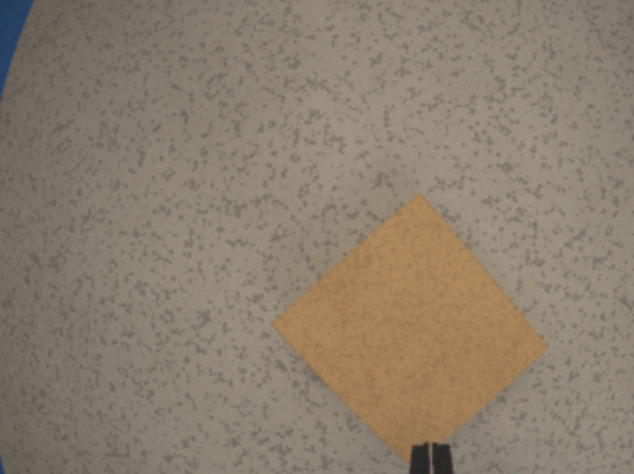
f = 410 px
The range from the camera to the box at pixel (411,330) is 175 mm.
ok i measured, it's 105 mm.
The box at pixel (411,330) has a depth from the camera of 105 mm.
